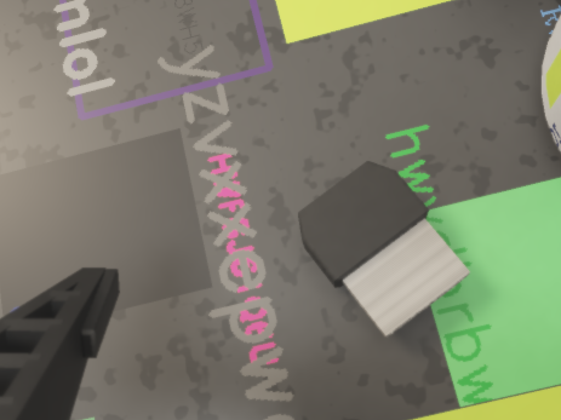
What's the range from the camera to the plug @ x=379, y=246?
16.2 cm
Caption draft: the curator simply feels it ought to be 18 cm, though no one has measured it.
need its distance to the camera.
16.2 cm
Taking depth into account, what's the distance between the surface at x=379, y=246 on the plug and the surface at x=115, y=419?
7.4 cm
